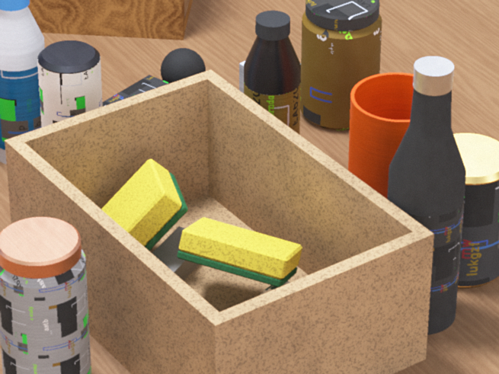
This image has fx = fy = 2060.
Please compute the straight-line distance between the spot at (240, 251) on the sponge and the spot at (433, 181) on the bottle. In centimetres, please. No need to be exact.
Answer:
They're about 16 cm apart.
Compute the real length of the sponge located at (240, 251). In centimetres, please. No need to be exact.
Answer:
My estimate is 10 cm.
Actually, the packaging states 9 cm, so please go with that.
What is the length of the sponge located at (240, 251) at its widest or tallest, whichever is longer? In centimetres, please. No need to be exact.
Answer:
You said it's 9 cm.
